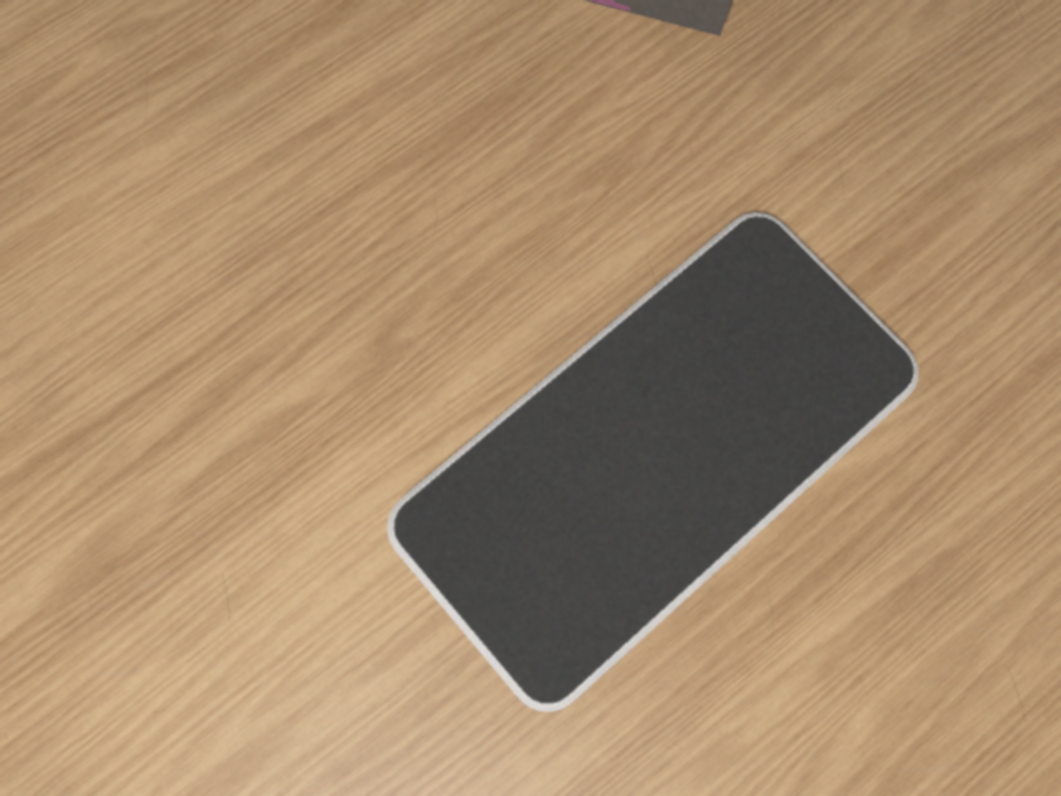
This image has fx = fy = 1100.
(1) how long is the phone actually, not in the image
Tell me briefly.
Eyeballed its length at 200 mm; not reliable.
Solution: The longest visible dimension of the phone is 157 mm.
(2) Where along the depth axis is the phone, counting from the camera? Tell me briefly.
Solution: The phone sits 328 mm from the camera.
